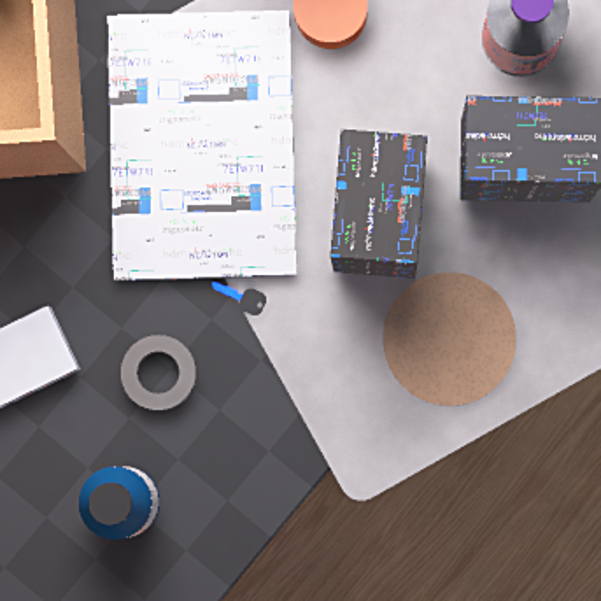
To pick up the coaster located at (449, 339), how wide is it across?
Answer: 0.3 feet
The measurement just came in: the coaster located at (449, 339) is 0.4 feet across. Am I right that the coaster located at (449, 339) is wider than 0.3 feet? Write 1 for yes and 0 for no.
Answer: 1
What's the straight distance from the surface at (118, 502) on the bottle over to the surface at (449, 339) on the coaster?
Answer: 1.2 feet
